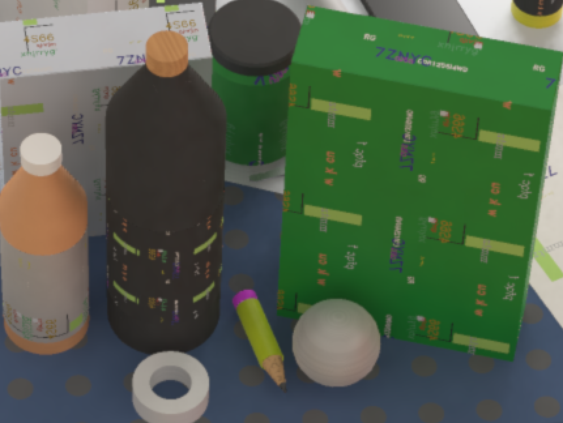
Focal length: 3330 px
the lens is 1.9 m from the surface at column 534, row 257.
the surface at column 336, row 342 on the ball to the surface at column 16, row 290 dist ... 0.18 m
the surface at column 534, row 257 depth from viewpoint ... 1.9 m
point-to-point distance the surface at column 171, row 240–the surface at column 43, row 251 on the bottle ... 0.07 m
